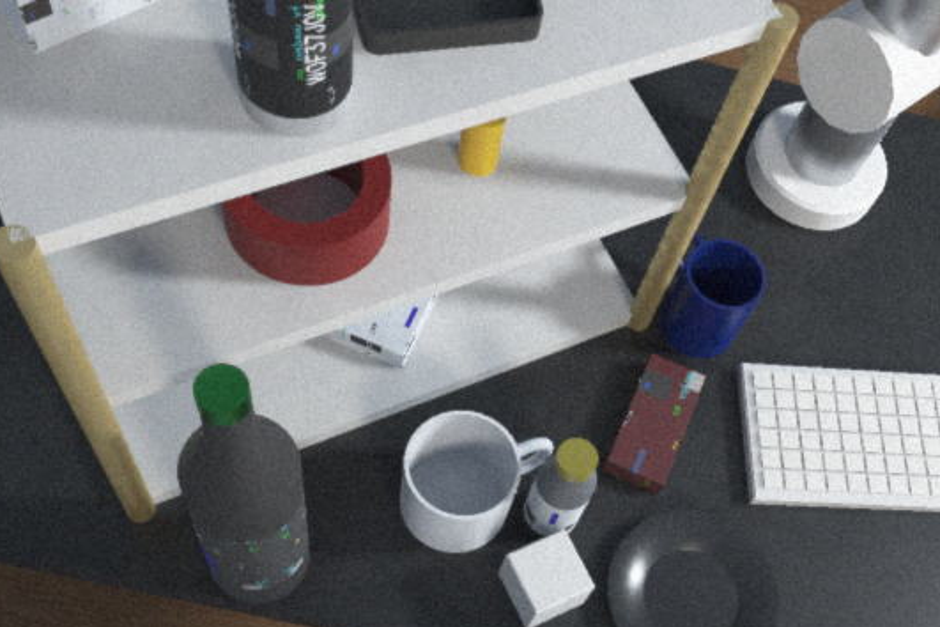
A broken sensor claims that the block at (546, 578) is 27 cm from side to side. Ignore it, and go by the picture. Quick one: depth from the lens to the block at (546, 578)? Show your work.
Actual span ≈ 6.1 cm
Edges: (510, 596), (580, 561)
Span in the image = √((580 − 510)² + (596 − 561)²) = 78 px
Focal length ≈ 1120 px
Depth = focal length × actual span / span in the image = 1120 × 6.1 / 78 = 87.6 cm
